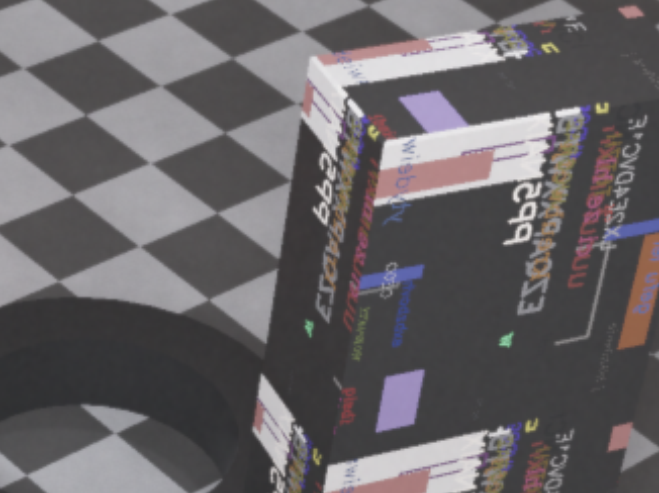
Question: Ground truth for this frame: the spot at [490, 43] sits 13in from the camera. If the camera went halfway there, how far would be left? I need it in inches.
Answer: 6.5

